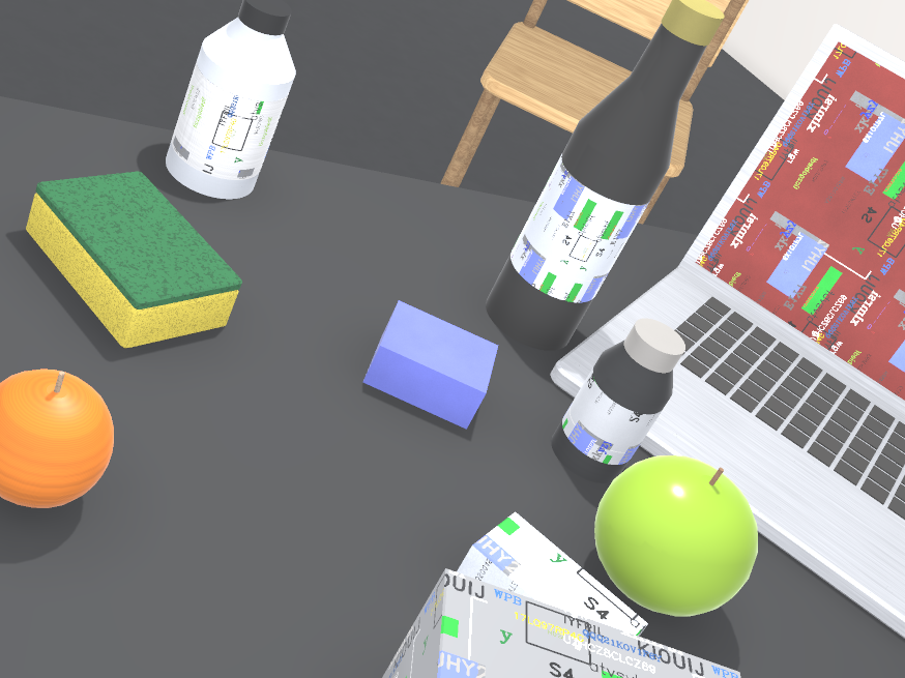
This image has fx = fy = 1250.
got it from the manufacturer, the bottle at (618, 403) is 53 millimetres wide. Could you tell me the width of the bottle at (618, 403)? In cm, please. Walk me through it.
Physical span ~ 5.3 cm (from the question)
So the width is 5.3 cm.
